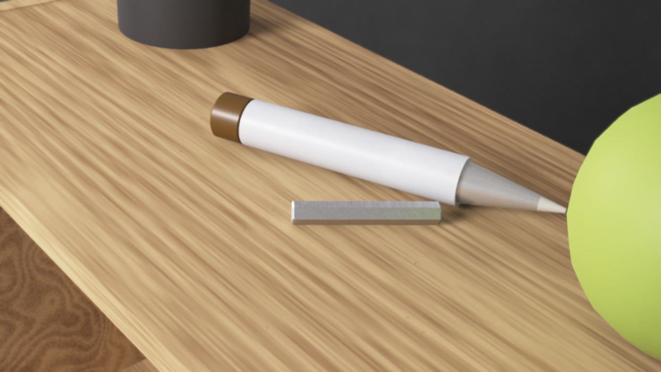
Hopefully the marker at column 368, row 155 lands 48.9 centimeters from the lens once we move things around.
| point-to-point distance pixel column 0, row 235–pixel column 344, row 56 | 20.8 centimeters |
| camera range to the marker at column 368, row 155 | 30.6 centimeters |
